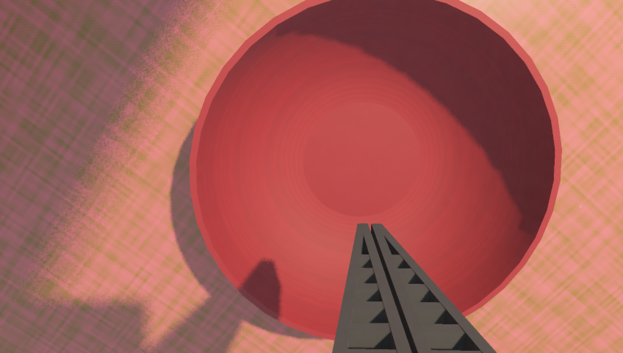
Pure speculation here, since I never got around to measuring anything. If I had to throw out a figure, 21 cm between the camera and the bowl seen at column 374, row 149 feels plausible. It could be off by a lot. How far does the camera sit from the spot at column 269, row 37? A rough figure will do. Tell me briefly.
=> Looks like 17 cm.
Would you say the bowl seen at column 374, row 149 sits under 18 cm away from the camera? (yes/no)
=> No.
